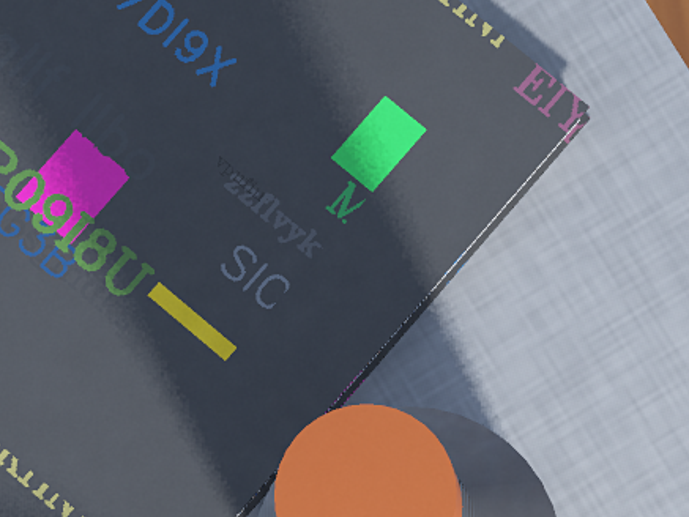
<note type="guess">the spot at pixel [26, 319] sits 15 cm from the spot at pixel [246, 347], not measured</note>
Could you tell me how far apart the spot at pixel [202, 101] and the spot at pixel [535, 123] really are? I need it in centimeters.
Approximately 7.9 cm.
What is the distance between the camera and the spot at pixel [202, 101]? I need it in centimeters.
Somewhere near 79.3 cm.
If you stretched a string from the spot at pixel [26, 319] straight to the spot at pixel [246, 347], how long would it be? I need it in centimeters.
About 5.2 cm, straight-line.
